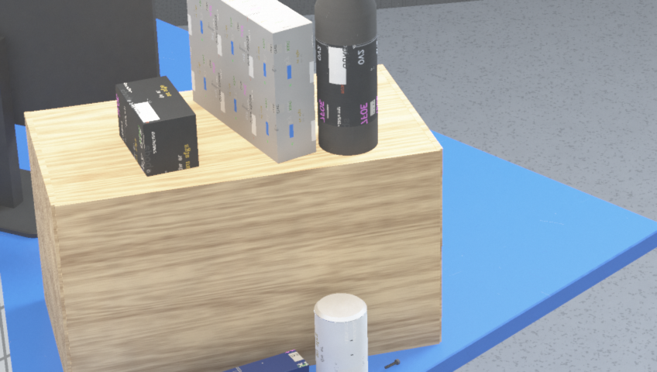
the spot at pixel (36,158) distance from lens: 2.4 m
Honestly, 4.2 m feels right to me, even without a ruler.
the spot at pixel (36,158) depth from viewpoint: 2.4 m
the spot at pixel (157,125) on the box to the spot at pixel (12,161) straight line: 0.6 m
